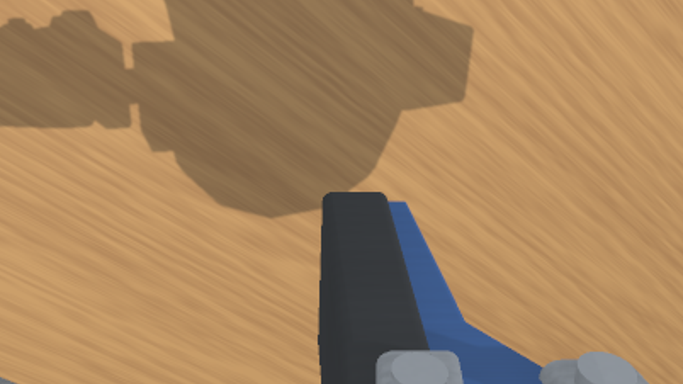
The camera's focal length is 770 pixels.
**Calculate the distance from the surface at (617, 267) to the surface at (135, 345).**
About 217 mm

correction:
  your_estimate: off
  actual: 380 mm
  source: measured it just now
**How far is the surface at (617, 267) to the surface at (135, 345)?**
380 mm

